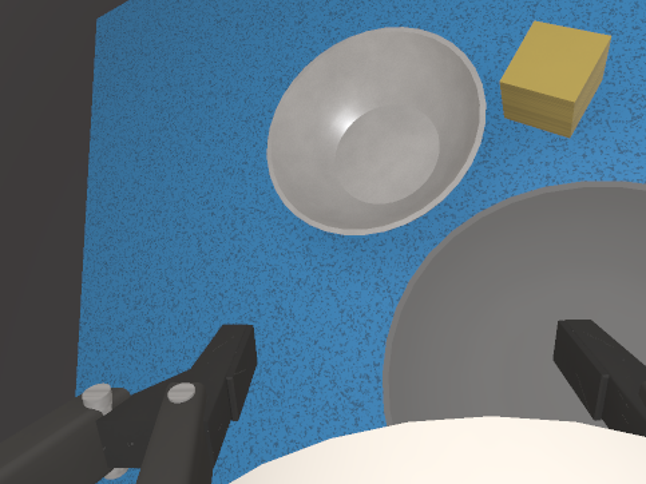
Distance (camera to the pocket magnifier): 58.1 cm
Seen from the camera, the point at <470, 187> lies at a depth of 26.1 cm.
